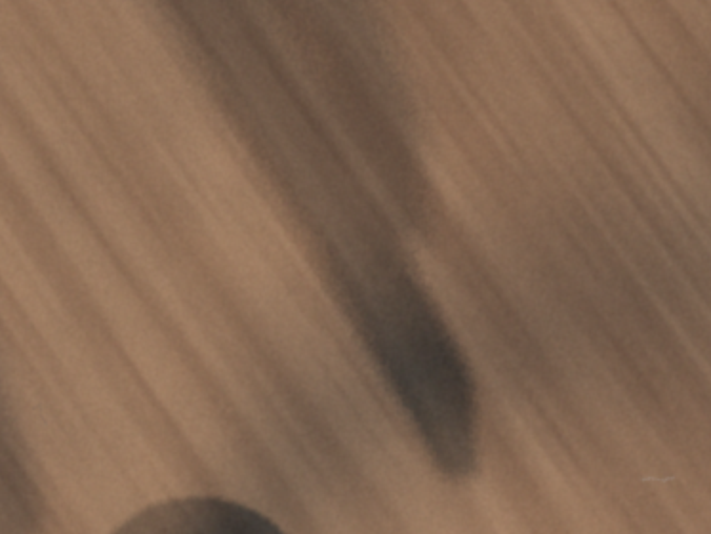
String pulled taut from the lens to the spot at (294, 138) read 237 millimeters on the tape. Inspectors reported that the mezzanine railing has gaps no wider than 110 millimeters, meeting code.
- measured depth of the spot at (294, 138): 237 millimeters
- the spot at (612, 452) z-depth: 230 millimeters
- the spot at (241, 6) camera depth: 240 millimeters
